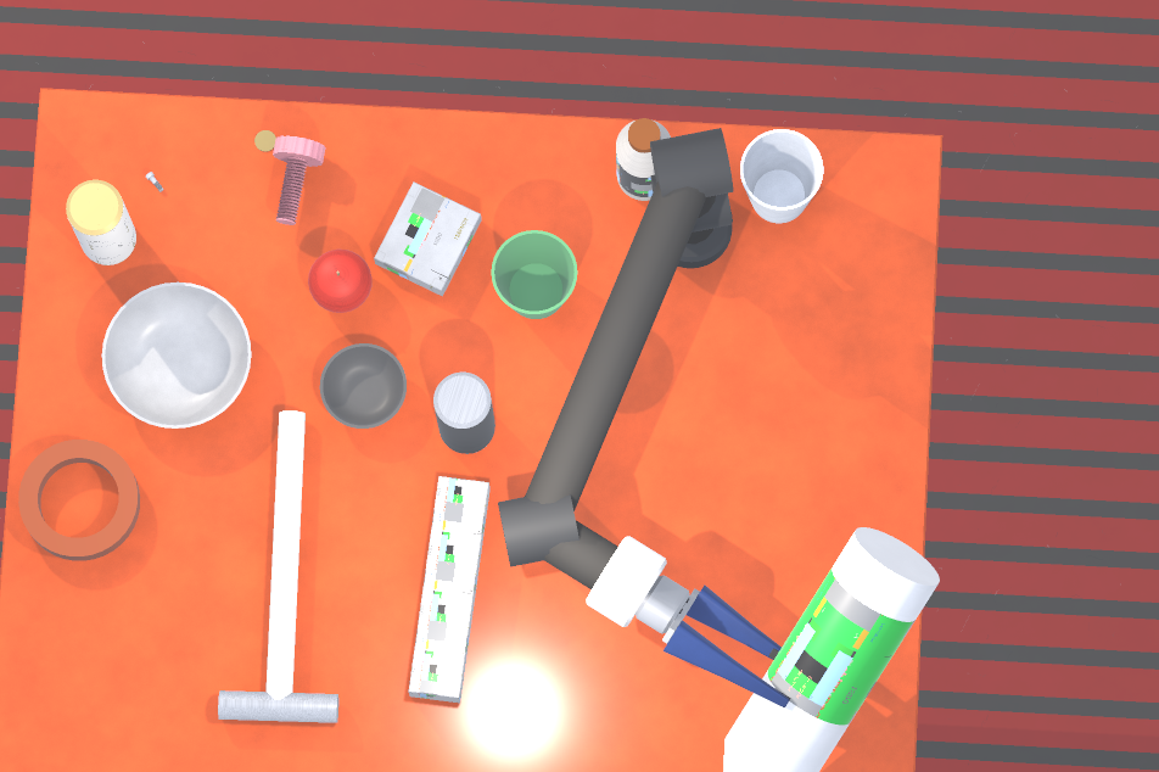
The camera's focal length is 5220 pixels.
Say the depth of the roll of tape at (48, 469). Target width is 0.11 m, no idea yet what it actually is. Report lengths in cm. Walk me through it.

Actual size ≈ 11.4 cm
Edge pixels: (36, 457), (122, 542)
Size in pixels = sqrt((122 - 36)^2 + (542 - 457)^2) = 121 px
Depth = focal length * actual size / size in pixels = 5220 * 11.4 / 121 = 491.8 cm
